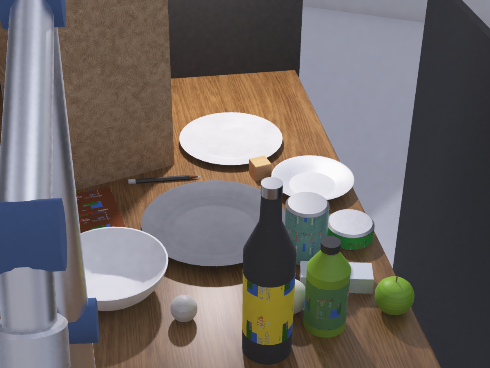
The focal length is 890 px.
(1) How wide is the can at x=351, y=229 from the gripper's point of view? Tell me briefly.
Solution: The true width of the can at x=351, y=229 is 0.08 meters.
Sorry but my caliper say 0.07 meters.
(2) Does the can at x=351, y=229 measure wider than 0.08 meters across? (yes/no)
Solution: no
